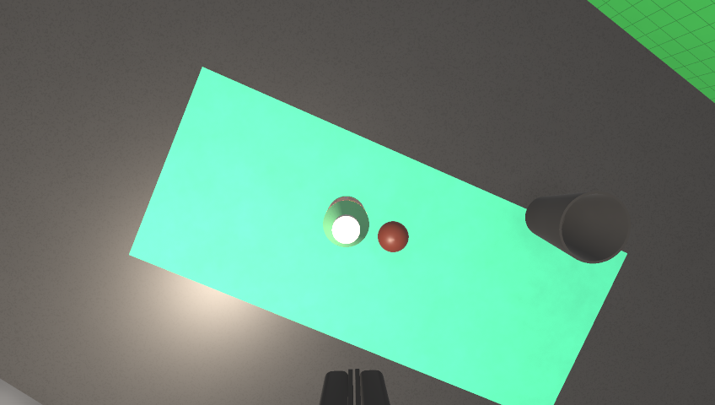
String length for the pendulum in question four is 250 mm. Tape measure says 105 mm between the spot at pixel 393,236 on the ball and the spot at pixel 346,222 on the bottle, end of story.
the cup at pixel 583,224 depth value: 447 mm
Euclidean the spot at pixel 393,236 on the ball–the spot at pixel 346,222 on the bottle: 105 mm
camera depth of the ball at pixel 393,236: 438 mm
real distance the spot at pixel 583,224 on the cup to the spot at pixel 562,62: 205 mm
